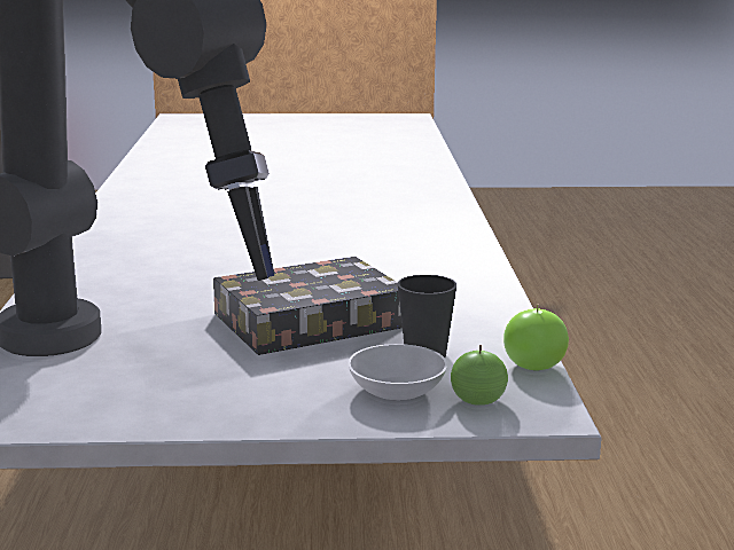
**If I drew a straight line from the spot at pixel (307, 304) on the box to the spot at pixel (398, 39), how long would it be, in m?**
~1.69 metres.

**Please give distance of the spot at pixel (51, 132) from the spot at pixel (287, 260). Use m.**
~0.52 metres.

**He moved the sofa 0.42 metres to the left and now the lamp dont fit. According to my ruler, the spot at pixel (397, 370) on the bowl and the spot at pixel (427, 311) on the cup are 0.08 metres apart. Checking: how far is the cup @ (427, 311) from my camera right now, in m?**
~1.28 metres.

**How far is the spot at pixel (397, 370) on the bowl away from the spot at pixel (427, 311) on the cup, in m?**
0.08 metres.

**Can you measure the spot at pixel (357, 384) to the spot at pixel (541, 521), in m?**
~1.52 metres.

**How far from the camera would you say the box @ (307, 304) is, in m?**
~1.35 metres.

